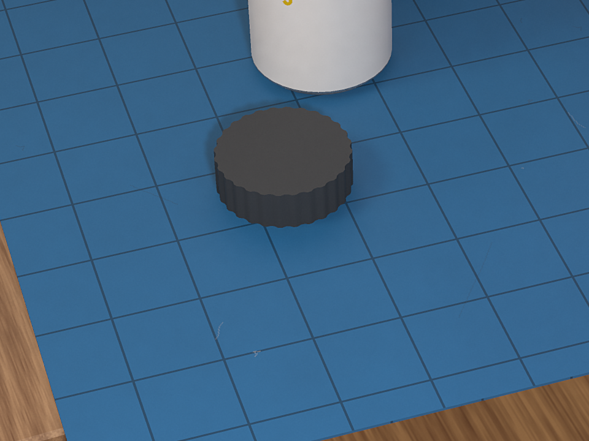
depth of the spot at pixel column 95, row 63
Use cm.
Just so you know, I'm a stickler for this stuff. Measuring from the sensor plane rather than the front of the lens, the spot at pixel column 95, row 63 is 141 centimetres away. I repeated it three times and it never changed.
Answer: 141
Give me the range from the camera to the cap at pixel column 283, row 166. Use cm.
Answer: 129.2
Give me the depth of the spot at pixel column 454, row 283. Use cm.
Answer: 125.1
